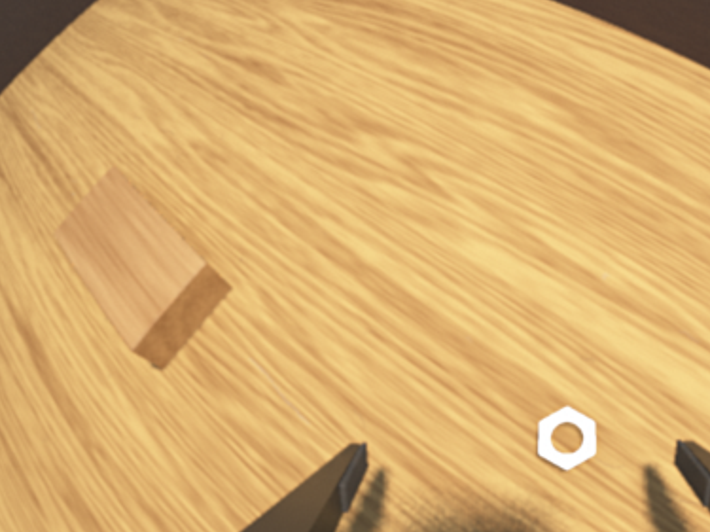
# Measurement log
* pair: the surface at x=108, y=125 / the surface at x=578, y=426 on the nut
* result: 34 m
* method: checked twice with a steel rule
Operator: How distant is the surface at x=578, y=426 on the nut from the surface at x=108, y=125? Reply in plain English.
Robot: That 34 m doesn't fit this picture. I'd estimate 34.3 cm.
